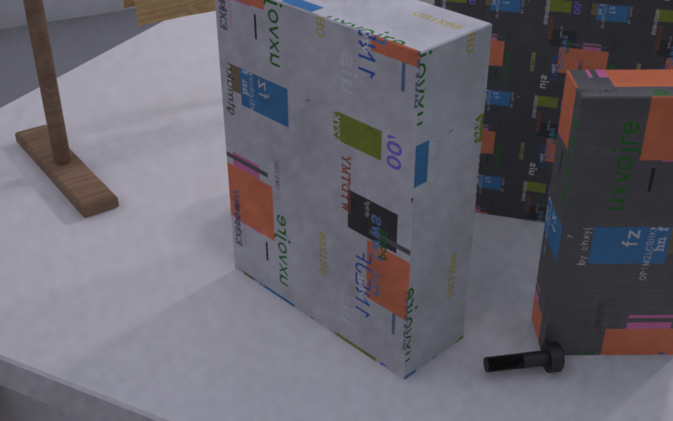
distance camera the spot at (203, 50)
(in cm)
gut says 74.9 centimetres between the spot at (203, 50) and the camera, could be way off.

101.6 centimetres

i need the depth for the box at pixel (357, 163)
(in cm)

51.1 centimetres

